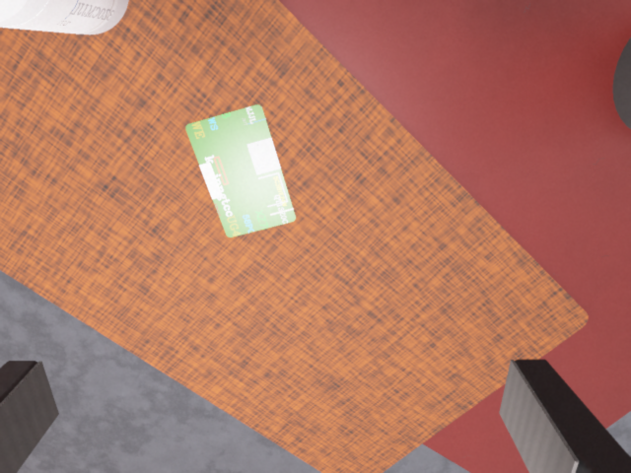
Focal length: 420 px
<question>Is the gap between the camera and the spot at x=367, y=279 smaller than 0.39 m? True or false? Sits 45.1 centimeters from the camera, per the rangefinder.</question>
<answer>false</answer>
